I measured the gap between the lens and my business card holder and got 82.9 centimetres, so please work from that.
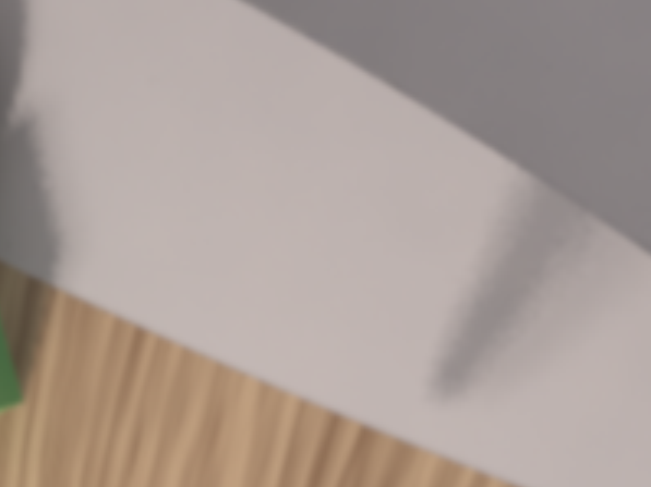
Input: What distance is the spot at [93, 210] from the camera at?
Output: Close to 21.9 centimetres.
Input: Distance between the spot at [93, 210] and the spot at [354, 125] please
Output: About 8.5 centimetres apart.
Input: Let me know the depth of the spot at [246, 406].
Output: 20 centimetres.
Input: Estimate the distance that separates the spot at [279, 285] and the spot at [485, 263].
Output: Roughly 5.5 centimetres.
